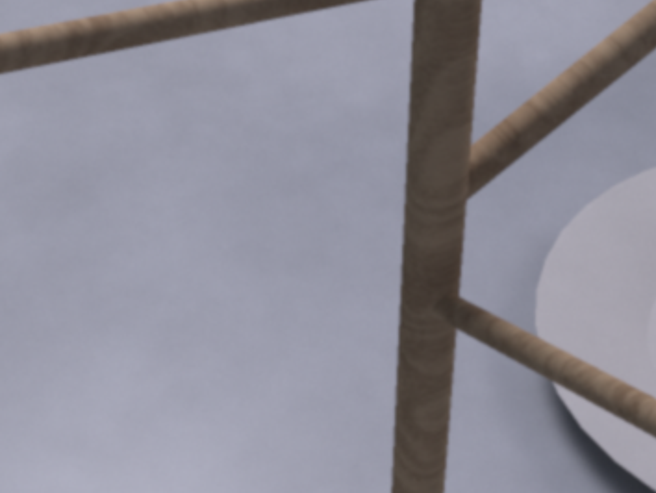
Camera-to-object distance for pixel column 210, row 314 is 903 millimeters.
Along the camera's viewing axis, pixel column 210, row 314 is 903 millimeters out.
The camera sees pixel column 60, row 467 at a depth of 832 millimeters.
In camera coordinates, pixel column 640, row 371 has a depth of 865 millimeters.
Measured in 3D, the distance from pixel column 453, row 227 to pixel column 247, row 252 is 456 millimeters.
